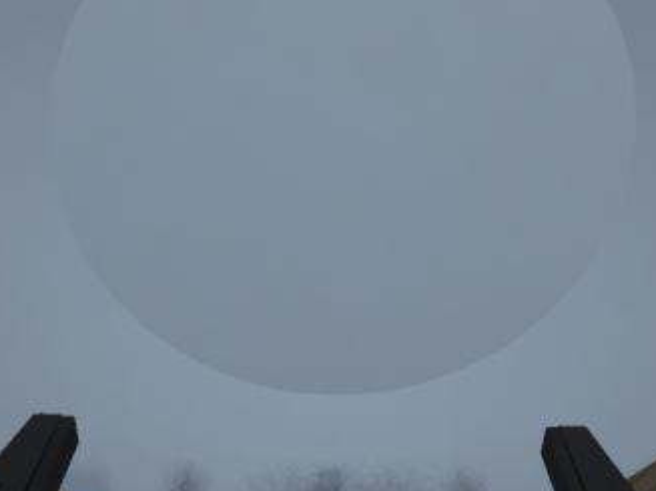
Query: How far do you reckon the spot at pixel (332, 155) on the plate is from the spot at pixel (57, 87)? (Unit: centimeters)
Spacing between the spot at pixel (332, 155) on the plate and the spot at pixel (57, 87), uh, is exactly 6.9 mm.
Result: 6.9 mm can't be right. It looks like about 6.9 cm.
